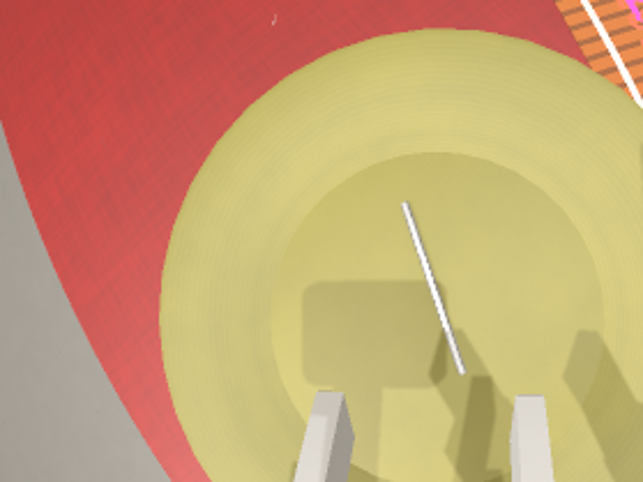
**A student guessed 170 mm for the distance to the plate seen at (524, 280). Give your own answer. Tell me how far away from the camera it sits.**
About 201 mm

